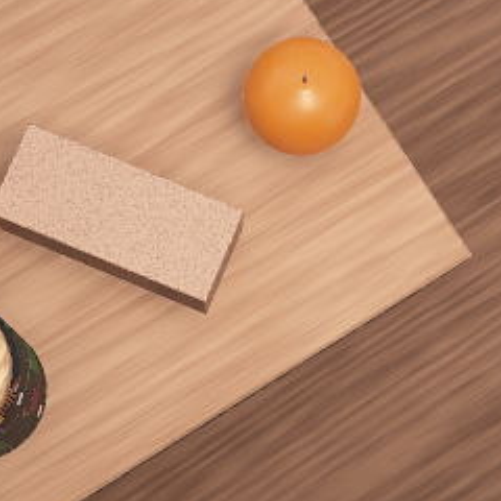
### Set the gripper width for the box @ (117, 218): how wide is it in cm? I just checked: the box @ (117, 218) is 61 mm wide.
I'll go with the given 6.1 cm.

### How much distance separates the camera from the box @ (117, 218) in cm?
The camera is 85 cm from the box @ (117, 218).

